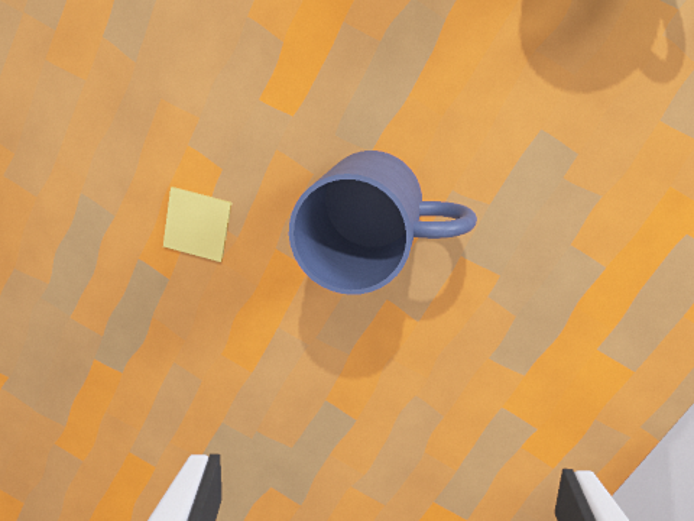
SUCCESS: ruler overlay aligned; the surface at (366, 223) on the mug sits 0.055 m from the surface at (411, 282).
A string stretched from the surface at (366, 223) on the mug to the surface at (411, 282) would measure 0.055 m.
